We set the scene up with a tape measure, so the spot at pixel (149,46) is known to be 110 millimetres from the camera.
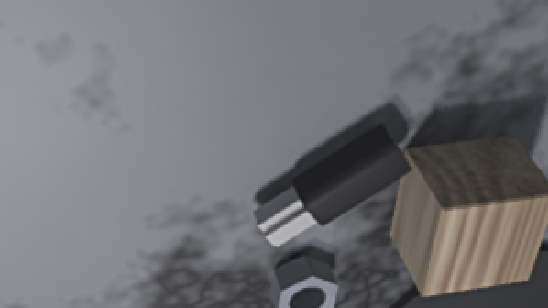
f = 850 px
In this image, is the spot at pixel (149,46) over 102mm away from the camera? Yes
